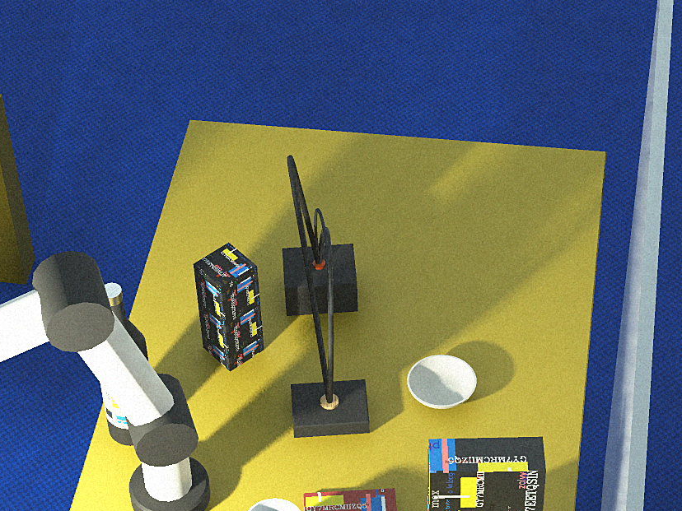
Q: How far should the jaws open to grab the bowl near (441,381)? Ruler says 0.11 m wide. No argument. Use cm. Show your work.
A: Physical size = 11.0 cm (your figure)
No estimate is needed, so the answer is 11.0 cm.
